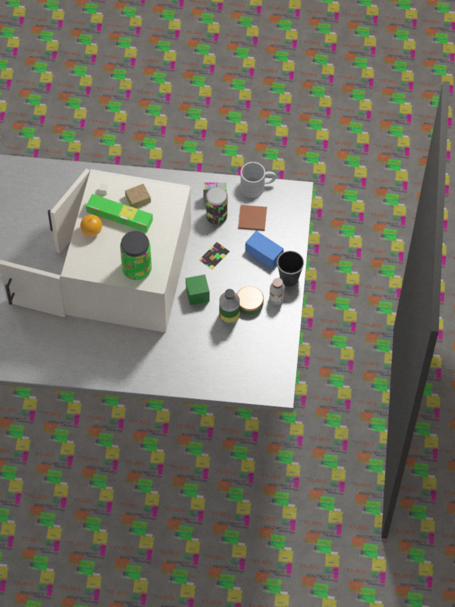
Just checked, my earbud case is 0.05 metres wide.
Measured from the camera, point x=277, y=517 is 5.76 metres away.
